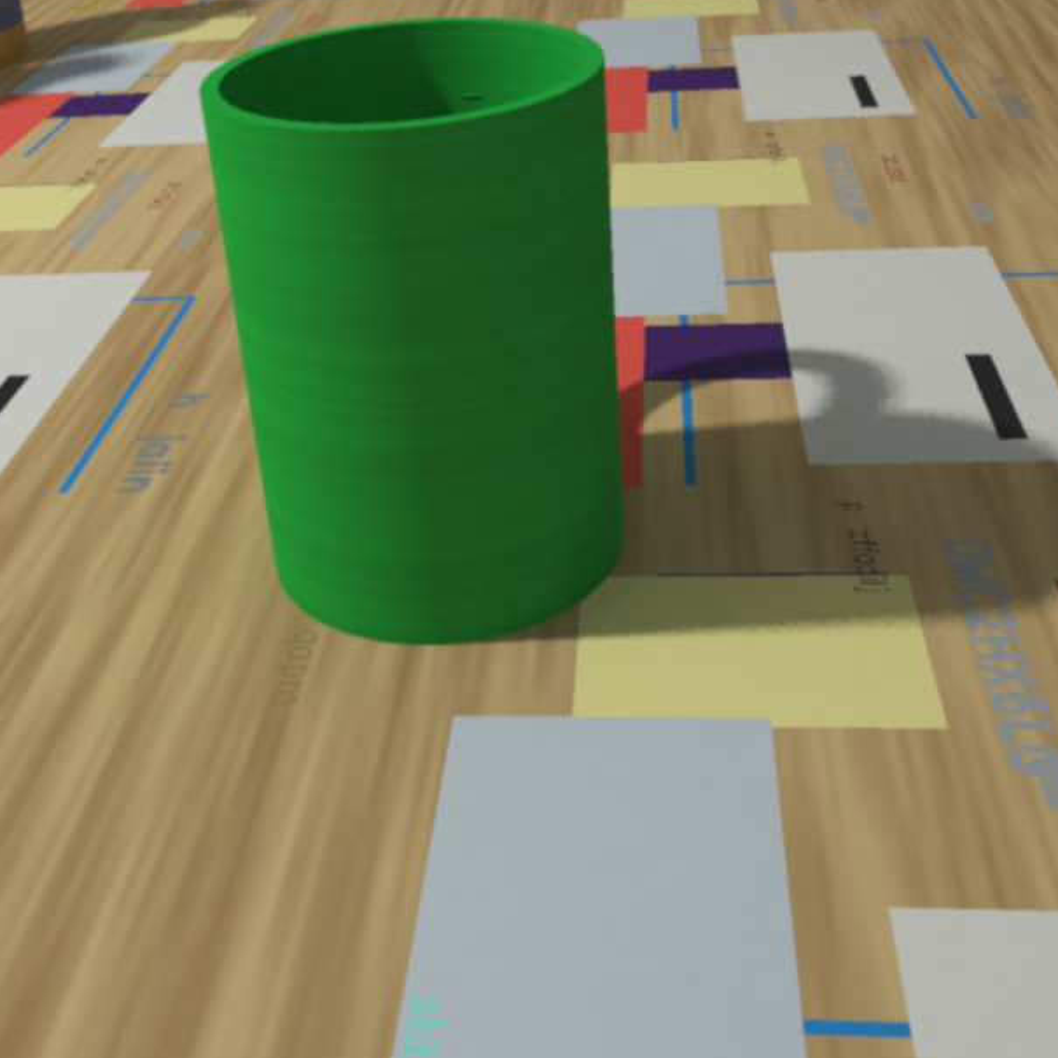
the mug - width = 6 centimetres
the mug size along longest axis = 11 centimetres
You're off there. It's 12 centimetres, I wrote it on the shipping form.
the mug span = 12 centimetres
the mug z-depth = 25 centimetres
